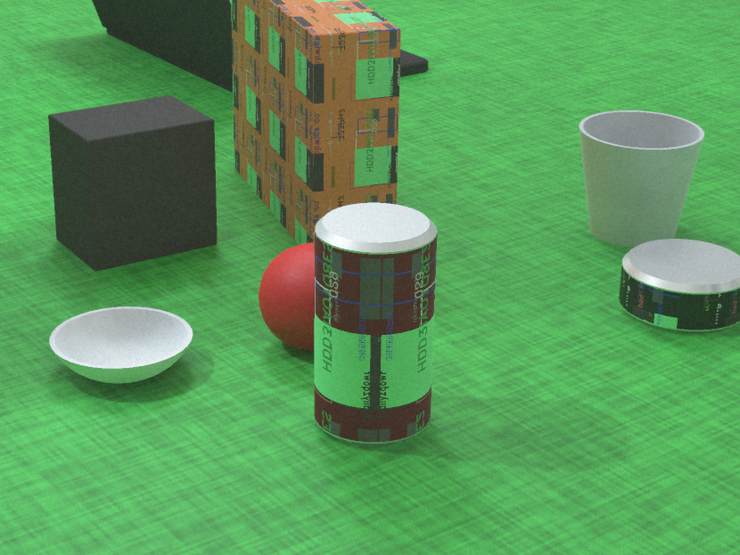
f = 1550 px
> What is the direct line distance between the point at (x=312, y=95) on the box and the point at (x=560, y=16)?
77.4 centimeters.
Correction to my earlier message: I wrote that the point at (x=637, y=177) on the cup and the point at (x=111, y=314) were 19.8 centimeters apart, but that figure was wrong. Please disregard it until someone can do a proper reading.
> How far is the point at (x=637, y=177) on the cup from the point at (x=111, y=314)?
38.6 centimeters.
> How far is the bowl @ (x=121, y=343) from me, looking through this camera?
95.7 centimeters.
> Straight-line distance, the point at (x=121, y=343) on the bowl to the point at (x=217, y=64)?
54.7 centimeters.
